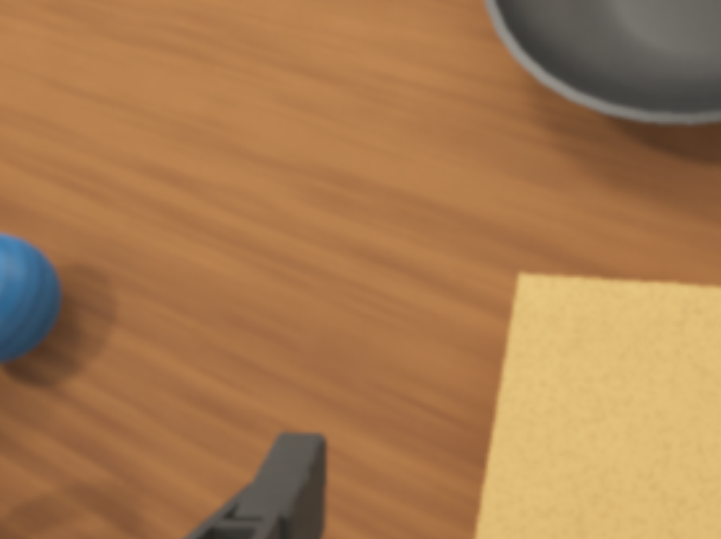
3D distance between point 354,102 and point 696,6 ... 117 millimetres.
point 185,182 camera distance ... 323 millimetres.
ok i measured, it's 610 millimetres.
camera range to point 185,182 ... 610 millimetres.
